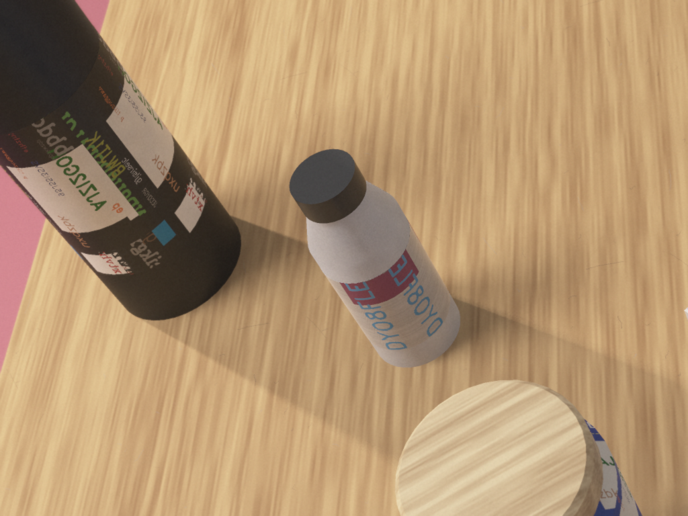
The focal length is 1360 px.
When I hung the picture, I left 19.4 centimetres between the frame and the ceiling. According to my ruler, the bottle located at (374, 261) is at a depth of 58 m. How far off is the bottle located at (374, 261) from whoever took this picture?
It looks closer to 58 centimetres, so I'd double-check that 58 m.
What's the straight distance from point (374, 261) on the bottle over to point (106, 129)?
roughly 14.8 centimetres
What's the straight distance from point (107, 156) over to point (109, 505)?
roughly 16.9 centimetres
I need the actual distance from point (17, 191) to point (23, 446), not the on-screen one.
roughly 159.3 centimetres
